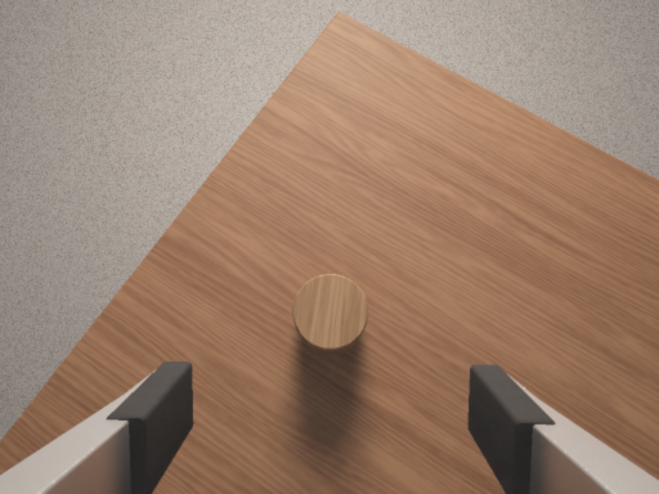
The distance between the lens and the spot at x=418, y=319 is 31.9 cm.
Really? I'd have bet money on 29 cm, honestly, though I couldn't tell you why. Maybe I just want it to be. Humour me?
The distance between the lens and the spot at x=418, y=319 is 31.9 cm.
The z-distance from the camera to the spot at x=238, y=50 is 127.5 cm.
